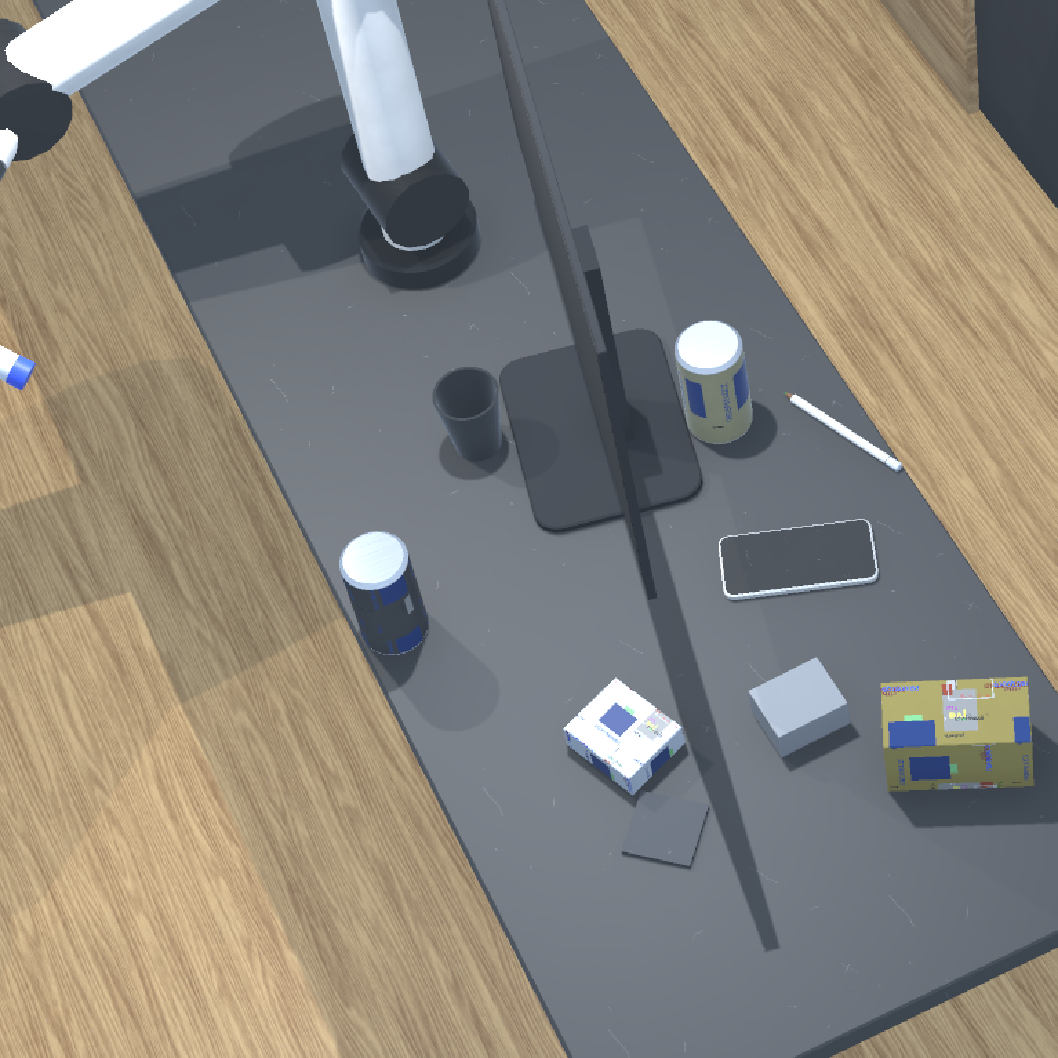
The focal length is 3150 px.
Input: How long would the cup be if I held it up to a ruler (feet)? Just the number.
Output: 0.3
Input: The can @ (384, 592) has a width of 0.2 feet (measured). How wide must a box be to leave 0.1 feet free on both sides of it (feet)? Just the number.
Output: 0.4
